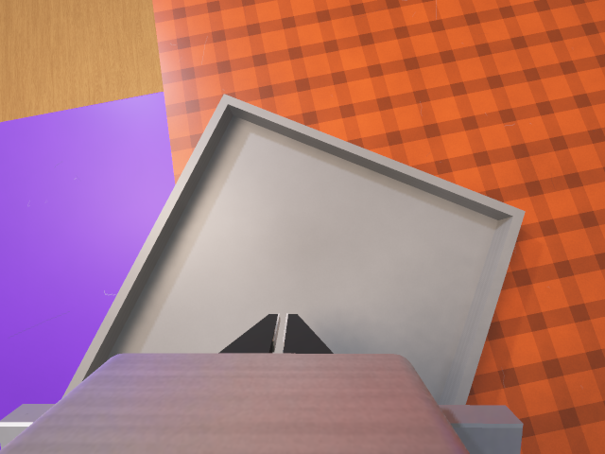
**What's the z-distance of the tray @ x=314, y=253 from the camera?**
Approx. 6.3 inches.

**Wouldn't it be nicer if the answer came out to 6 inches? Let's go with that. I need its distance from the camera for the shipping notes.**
Approx. 6.3 inches.

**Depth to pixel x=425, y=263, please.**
Approx. 6.2 inches.

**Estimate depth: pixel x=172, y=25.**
Approx. 7.6 inches.

